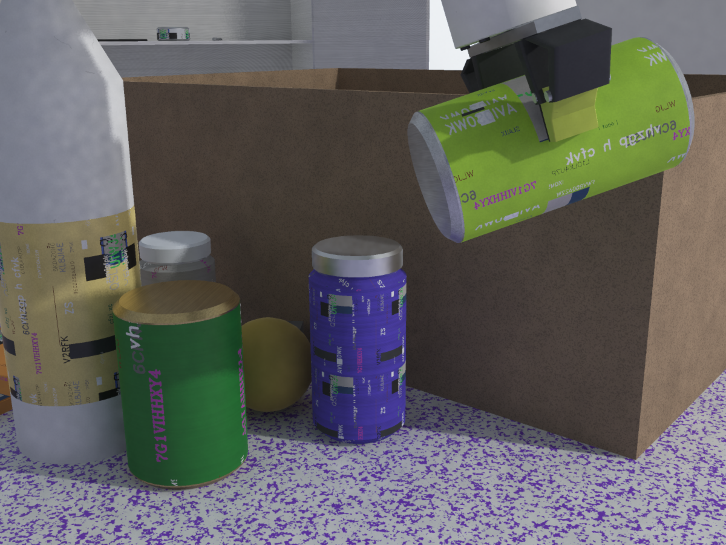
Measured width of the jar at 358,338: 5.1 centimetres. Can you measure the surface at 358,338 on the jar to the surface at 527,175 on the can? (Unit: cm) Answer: Roughly 15 centimetres.
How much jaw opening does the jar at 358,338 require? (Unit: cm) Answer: 5.1 centimetres.
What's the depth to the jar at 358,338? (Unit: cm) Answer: Roughly 41.2 centimetres.
